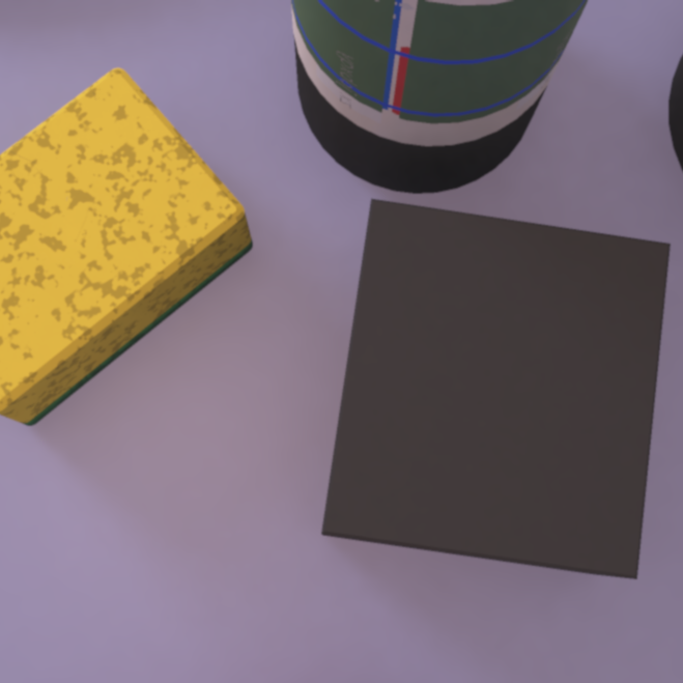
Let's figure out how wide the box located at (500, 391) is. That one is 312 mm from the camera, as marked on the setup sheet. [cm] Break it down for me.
Distance from the camera ≈ 31.2 cm, as given
Opposite edges: (346, 366), (653, 411)
Size in pixels = √((653 − 346)² + (411 − 366)²) = 310 px
Focal length ≈ 1060 px
True size = distance from the camera × size in pixels / focal length = 31.2 × 310 / 1060 = 9.1 cm
